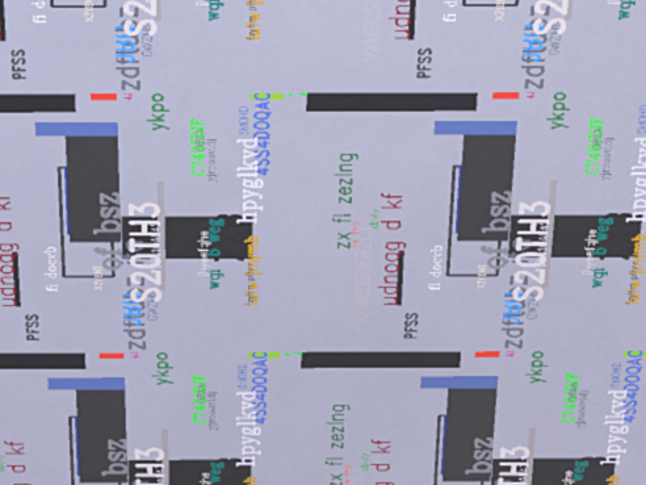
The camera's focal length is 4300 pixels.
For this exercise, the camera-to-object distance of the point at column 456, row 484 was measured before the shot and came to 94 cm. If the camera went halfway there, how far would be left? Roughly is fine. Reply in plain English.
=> That comes to 47 cm.
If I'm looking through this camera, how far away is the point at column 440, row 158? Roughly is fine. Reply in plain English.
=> Depth: 86 cm.
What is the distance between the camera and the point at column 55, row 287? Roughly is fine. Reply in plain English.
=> The depth is 89 cm.
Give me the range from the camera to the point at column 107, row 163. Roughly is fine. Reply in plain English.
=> It's 86 cm away.
